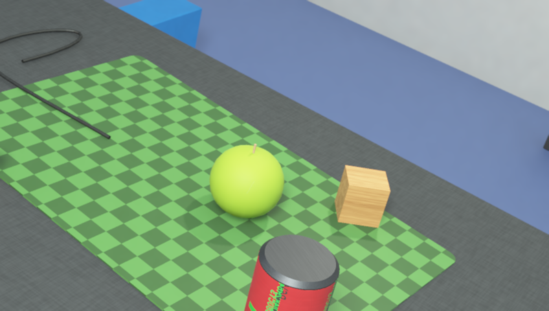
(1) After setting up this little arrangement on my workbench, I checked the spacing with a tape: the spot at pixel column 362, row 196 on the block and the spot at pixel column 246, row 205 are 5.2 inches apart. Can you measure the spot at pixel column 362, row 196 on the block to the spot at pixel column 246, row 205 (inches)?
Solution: 5.2 inches
